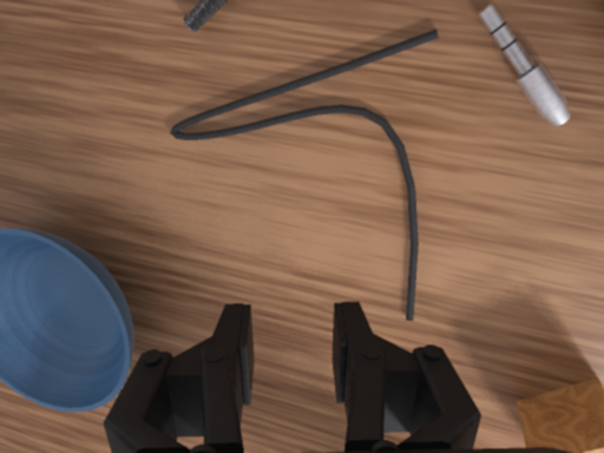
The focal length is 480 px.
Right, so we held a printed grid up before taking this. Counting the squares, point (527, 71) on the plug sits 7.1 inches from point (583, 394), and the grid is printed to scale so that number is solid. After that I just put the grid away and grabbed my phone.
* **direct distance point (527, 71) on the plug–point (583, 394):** 7.1 inches
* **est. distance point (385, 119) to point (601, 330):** 6.5 inches
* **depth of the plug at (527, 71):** 8.8 inches
